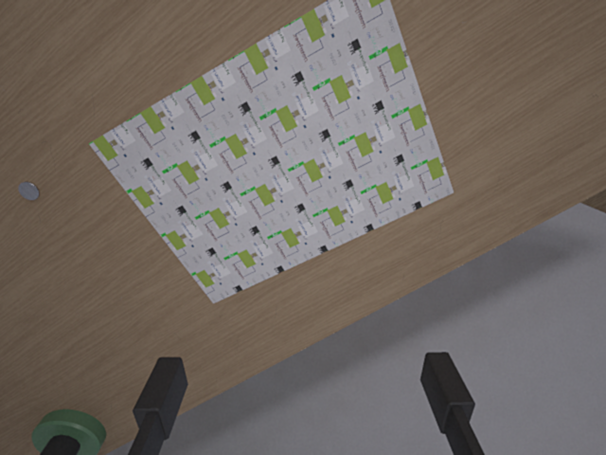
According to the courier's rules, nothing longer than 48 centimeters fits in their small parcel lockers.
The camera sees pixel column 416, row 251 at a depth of 36 centimeters.
